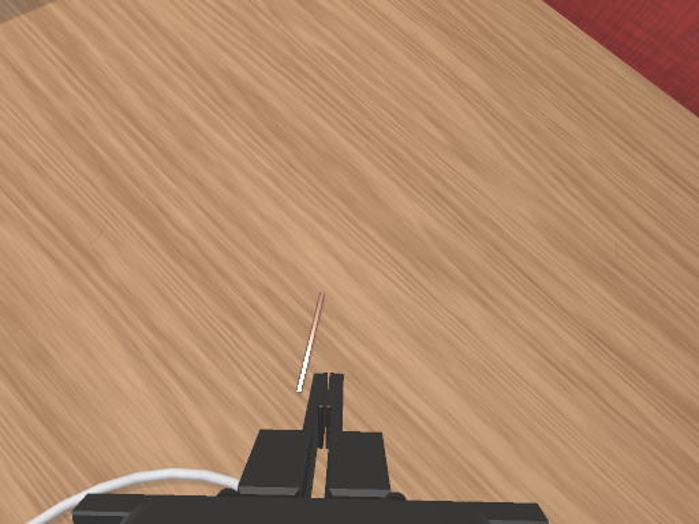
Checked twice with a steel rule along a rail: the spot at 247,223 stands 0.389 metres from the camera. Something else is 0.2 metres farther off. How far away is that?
It works out to 0.589 metres.

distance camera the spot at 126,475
That's 0.295 metres.

